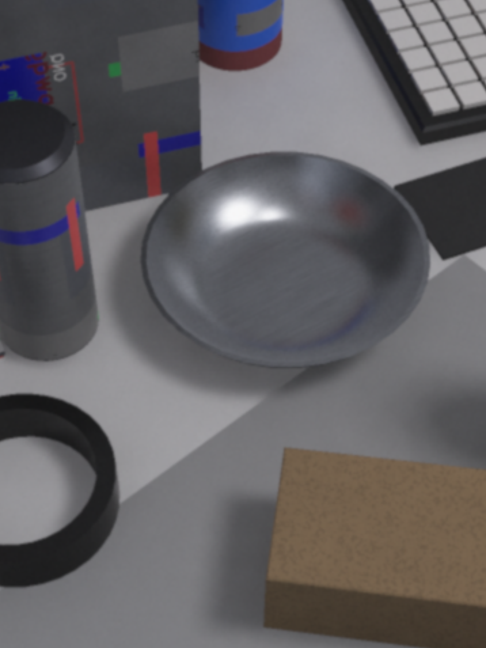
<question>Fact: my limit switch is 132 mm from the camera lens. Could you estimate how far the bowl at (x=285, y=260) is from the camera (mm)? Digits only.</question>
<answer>712</answer>
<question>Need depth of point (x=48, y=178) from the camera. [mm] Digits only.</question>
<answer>577</answer>
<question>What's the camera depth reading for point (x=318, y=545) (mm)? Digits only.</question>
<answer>550</answer>
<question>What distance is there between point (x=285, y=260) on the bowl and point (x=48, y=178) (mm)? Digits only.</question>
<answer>176</answer>
